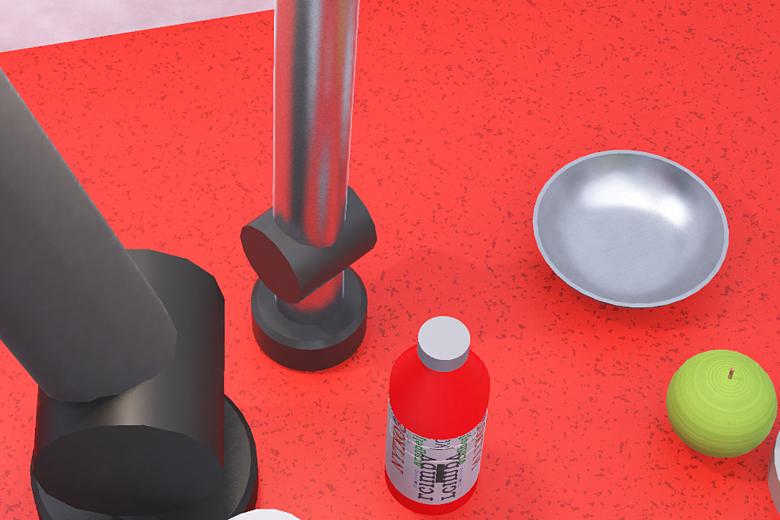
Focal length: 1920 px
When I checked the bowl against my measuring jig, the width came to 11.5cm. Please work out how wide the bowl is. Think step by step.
Physical size ≈ 11.5 cm (given)
Answer: 11.5 cm
